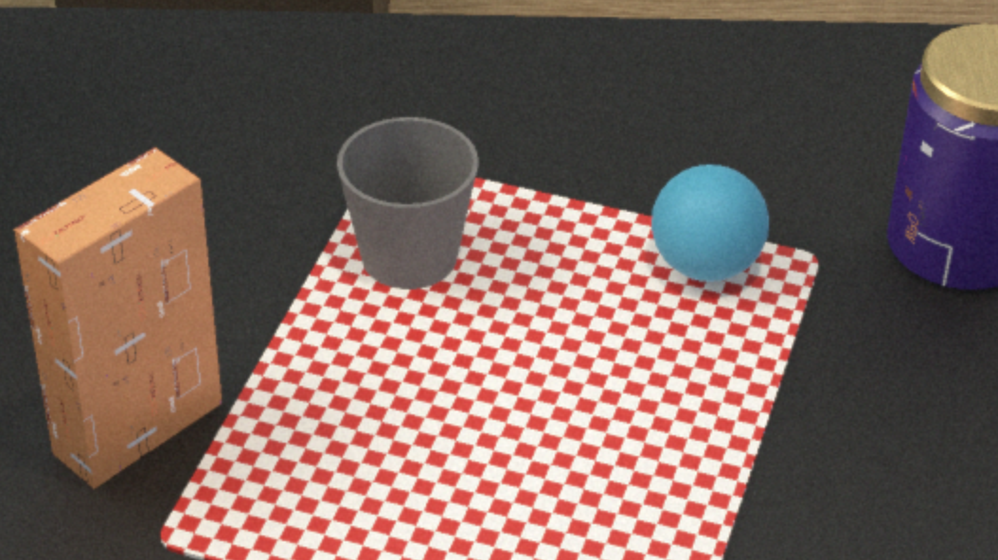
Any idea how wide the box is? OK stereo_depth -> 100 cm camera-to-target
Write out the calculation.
Depth ≈ 100.0 cm (as stated)
Endpoints: (33, 332), (211, 303)
Apparent size = √((211 − 33)² + (332 − 303)²) = 180 px
Focal length ≈ 2240 px
True size = depth × apparent size ÷ focal length = 100.0 × 180 ÷ 2240 = 8.0 cm
